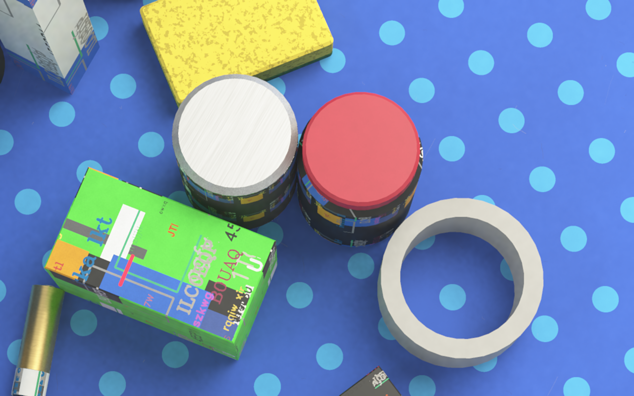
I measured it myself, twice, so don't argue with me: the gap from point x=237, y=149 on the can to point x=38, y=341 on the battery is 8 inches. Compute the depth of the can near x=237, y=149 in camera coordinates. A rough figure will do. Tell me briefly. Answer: The depth is 45 inches.
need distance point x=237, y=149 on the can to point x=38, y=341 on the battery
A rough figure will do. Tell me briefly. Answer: I get 8 inches.
